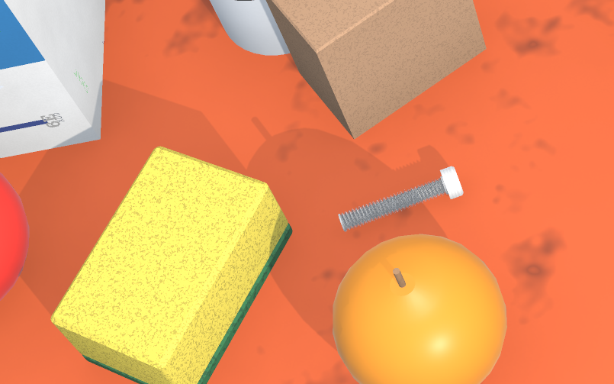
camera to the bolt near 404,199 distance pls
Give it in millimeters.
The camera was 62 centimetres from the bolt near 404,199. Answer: 620mm
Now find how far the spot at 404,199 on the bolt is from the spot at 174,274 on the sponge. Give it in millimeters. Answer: 98mm
